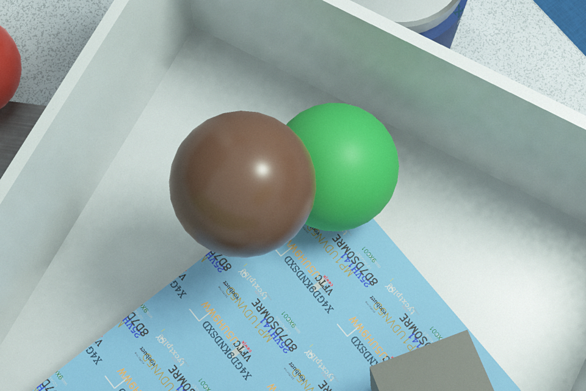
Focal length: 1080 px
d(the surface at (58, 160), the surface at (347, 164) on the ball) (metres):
0.144
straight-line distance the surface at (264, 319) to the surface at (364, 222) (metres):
0.076
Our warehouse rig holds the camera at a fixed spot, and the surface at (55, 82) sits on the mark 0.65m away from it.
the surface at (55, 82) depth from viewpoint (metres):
0.65
